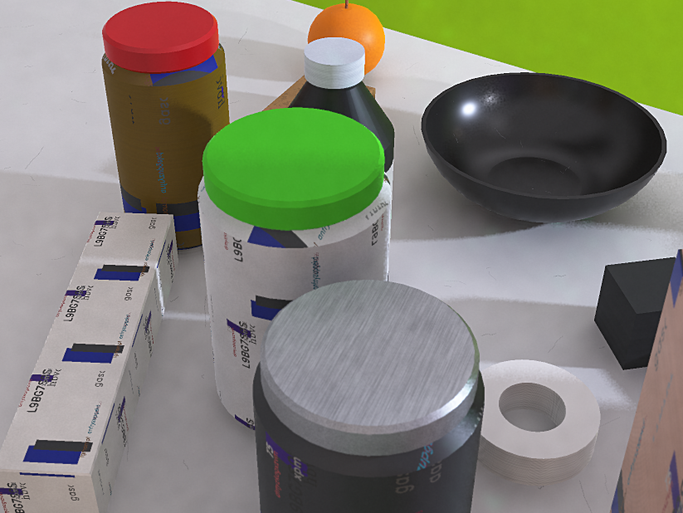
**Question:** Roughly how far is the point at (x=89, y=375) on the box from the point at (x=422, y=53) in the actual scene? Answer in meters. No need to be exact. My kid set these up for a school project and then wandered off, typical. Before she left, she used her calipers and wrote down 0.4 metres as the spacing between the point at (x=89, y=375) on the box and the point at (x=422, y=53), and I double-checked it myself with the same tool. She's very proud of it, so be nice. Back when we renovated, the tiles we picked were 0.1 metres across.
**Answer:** 0.4 metres.

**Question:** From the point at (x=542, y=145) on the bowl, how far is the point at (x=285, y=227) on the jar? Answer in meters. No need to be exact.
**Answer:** 0.3 metres.

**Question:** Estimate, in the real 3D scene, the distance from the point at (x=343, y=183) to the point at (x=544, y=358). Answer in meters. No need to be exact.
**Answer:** 0.17 metres.

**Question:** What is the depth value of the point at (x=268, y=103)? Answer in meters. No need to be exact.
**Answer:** 0.67 metres.

